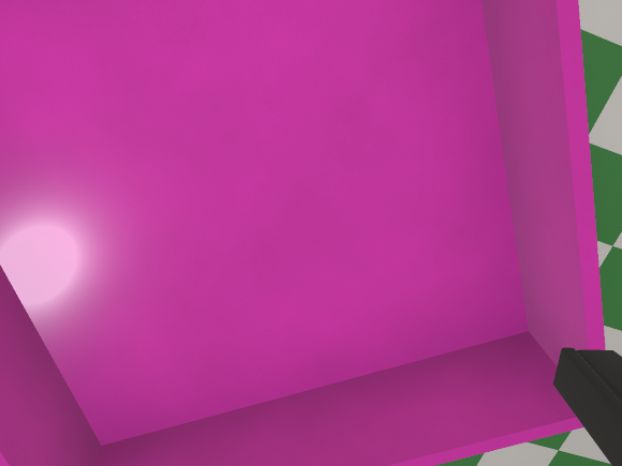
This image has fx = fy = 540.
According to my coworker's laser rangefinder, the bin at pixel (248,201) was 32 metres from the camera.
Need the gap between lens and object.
It looks closer to 0.21 metres, so I'd double-check that 32 metres.
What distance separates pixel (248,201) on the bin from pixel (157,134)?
0.042 metres.
